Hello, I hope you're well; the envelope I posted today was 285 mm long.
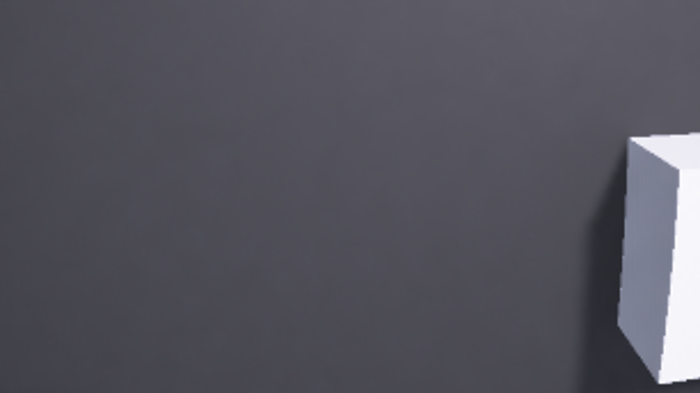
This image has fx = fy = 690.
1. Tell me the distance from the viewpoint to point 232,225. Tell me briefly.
The camera sees point 232,225 at a depth of 163 mm.
